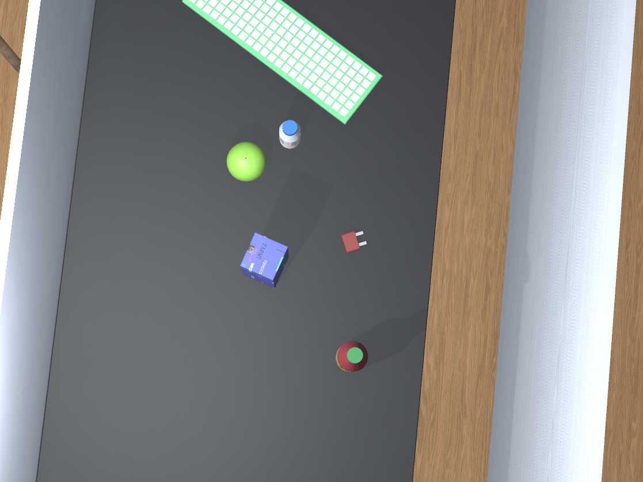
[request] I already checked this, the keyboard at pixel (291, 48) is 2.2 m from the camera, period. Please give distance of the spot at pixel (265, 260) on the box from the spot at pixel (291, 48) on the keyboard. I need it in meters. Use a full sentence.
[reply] In the real scene, the spot at pixel (265, 260) on the box and the spot at pixel (291, 48) on the keyboard are separated by 0.41 m, point to point.
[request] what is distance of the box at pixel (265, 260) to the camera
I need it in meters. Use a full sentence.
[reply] The depth of the box at pixel (265, 260) is 2 m.
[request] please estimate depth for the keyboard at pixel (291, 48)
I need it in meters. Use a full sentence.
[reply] The camera is separated from the keyboard at pixel (291, 48) by 2.2 m.
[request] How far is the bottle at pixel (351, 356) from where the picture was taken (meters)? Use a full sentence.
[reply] The distance from the camera to the bottle at pixel (351, 356) is 1.96 m.
